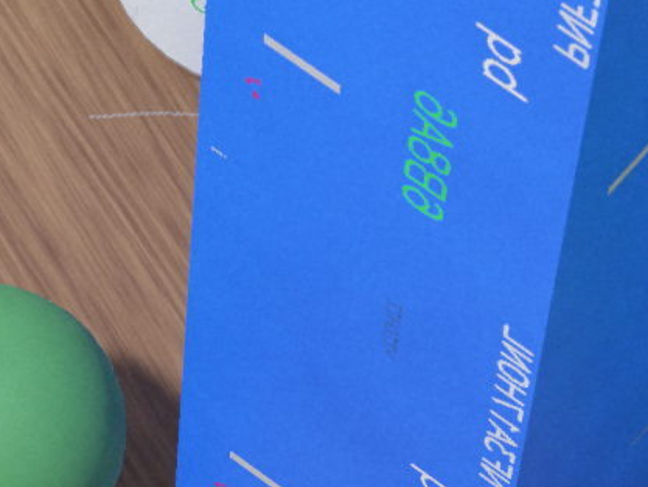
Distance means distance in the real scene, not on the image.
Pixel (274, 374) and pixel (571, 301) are 6.7 cm apart.
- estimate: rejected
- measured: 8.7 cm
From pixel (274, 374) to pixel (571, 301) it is 8.7 cm.
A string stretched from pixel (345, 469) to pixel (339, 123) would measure 10.3 cm.
